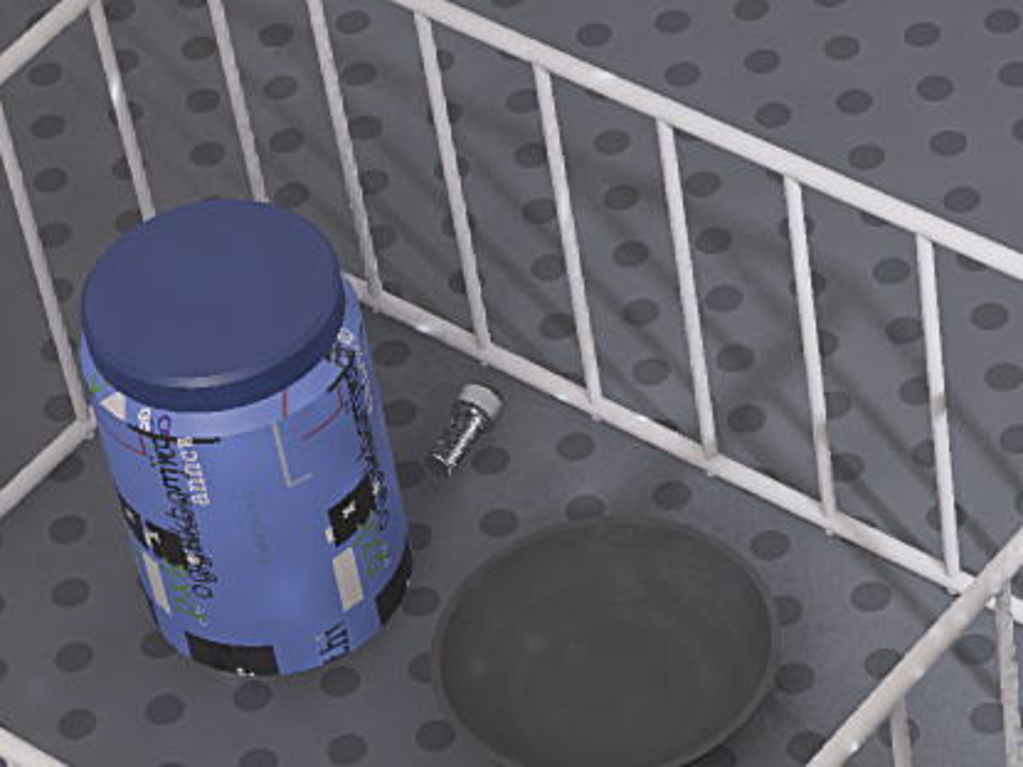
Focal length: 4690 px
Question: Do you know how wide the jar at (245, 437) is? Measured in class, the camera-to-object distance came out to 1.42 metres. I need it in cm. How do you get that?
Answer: Depth = 142.0 cm (your figure)
Edges: (108, 467), (380, 407)
Size in the image = √((380 - 108)² + (467 - 407)²) = 279 px
Physical size = depth × size in the image / focal length = 142.0 × 279 / 4690 = 8.4 cm
